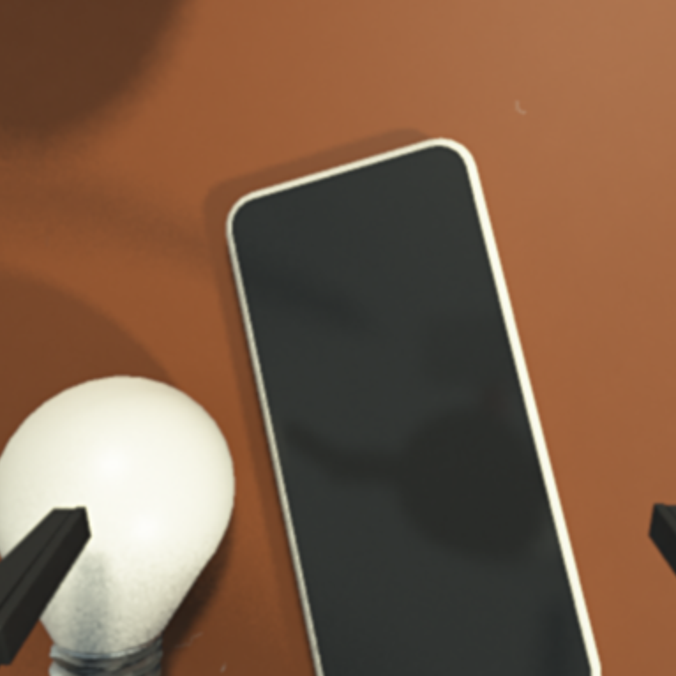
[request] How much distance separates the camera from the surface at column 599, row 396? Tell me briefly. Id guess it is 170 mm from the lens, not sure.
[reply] Maybe 149 mm.
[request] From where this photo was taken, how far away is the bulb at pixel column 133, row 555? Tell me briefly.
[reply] The depth is 124 mm.
